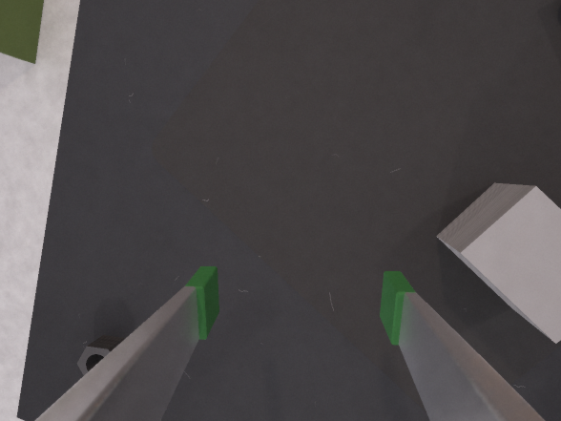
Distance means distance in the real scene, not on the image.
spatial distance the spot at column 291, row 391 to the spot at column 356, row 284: 8.1 cm
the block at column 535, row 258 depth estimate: 12 cm
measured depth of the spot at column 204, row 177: 18.3 cm
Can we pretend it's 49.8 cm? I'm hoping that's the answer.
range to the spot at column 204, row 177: 18.3 cm
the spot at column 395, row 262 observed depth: 16.6 cm
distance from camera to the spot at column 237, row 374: 19.5 cm
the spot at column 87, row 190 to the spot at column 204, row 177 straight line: 7.8 cm
